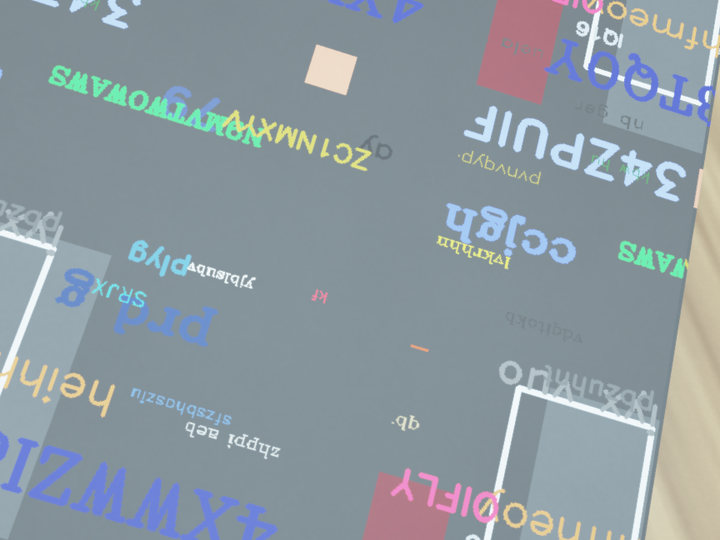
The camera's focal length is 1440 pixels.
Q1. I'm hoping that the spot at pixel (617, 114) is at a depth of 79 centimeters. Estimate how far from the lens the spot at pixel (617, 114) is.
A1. 27.2 centimeters

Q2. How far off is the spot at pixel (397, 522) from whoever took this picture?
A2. 23.1 centimeters

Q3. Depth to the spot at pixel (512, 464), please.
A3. 23.9 centimeters

